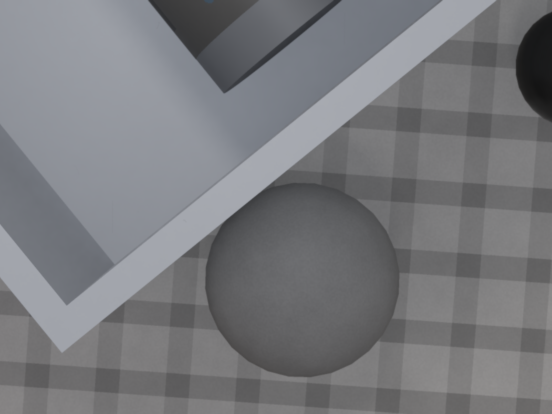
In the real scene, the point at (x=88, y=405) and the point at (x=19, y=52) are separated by 13 cm, point to point.
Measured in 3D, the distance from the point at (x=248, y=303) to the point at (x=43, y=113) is 11 cm.
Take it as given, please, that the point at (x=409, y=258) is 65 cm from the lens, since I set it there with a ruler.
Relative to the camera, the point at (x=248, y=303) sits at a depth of 58 cm.
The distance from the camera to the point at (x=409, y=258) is 65 cm.
